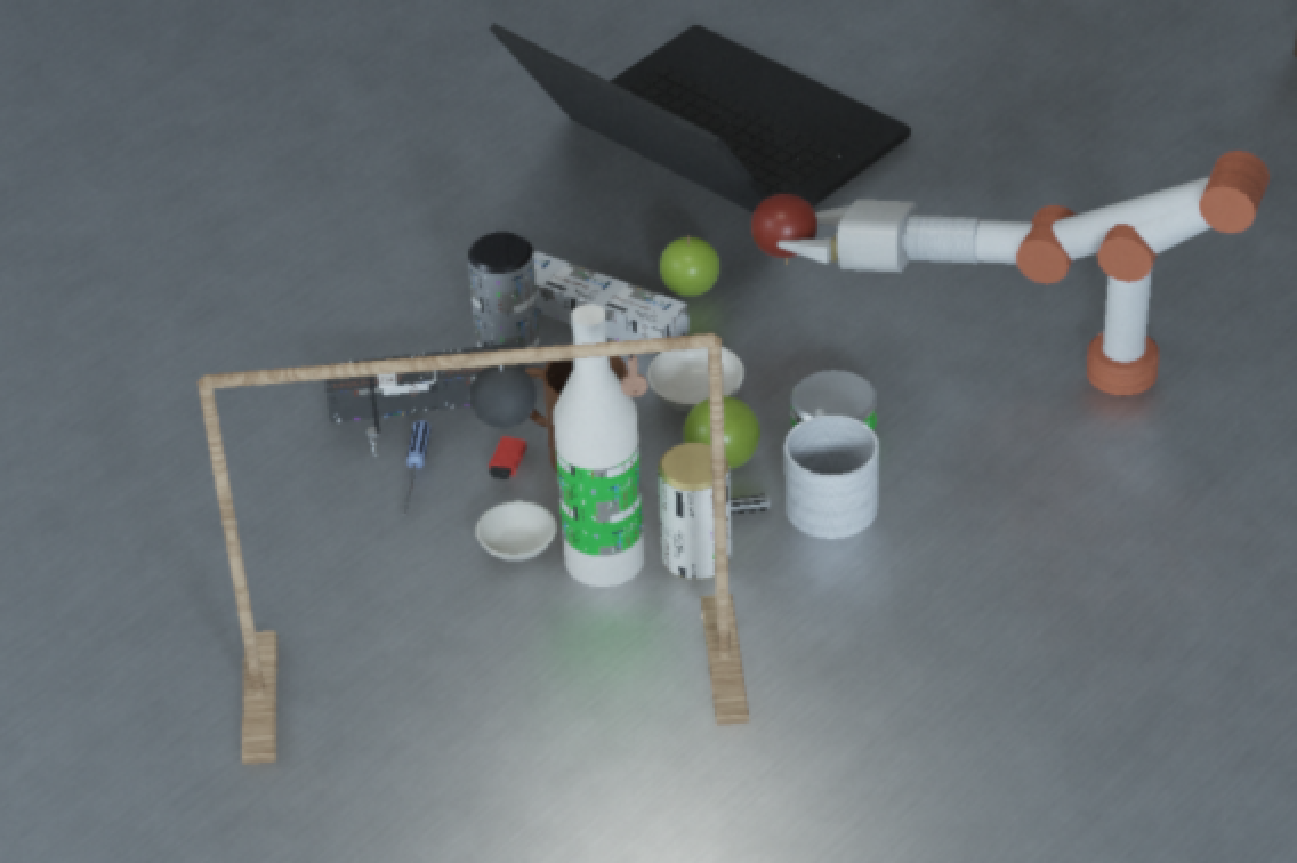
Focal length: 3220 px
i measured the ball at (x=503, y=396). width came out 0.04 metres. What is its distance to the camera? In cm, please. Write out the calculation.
Real size: about 4.0 cm (your figure)
Opposite edges: (471, 396), (535, 396)
Apparent size = 535 - 471 = 64 px
Depth = focal length * real size / apparent size = 3220 * 4.0 / 64 = 201.2 cm
